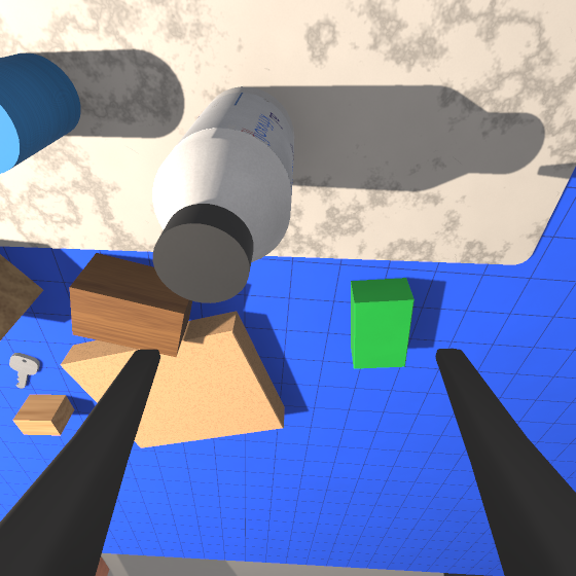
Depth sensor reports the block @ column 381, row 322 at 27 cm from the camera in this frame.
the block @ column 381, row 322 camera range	27 cm.
